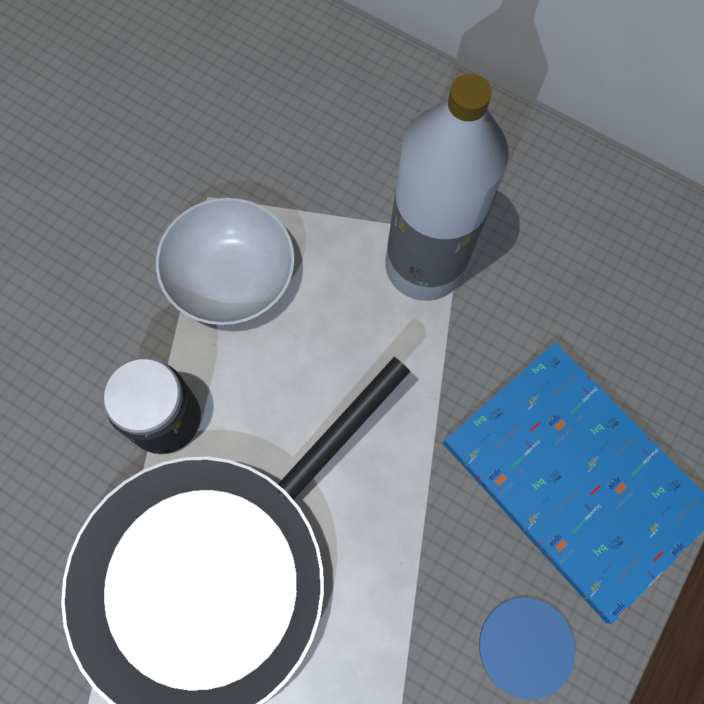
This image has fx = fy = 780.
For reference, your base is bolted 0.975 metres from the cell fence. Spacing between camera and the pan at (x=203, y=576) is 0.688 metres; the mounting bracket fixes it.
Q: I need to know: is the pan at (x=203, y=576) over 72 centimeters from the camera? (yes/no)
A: no
